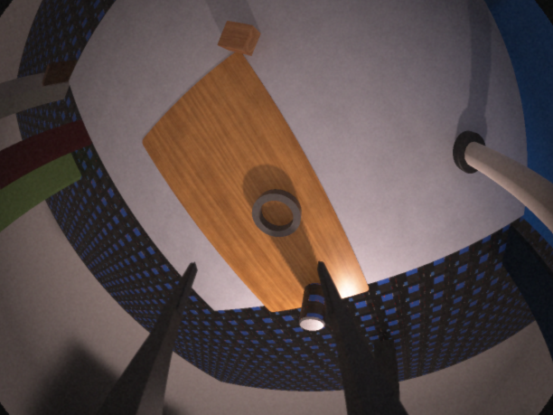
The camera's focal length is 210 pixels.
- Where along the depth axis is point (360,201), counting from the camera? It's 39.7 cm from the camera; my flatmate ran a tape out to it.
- 39.7 cm
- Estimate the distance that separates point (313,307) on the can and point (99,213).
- 237.2 cm
